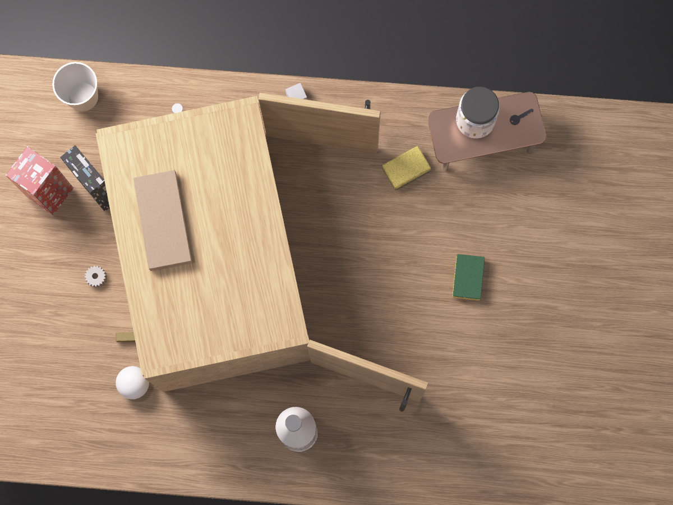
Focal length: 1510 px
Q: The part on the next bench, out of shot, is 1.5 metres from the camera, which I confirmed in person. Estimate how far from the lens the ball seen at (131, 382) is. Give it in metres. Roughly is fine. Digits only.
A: 3
